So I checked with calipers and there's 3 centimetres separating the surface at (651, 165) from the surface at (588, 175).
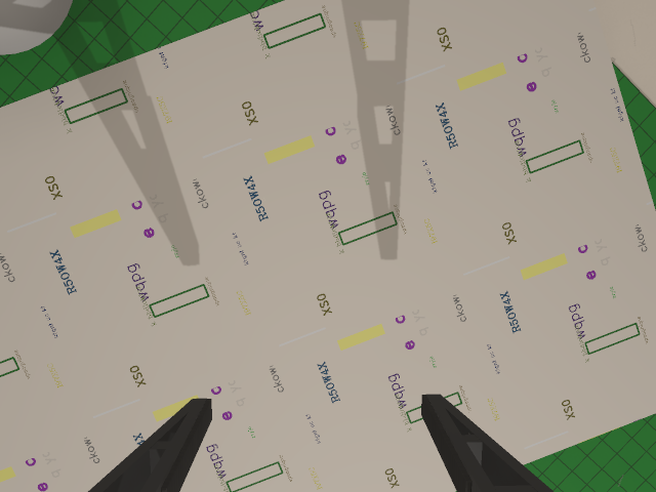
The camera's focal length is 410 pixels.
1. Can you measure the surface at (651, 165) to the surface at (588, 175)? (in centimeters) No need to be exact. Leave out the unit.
3
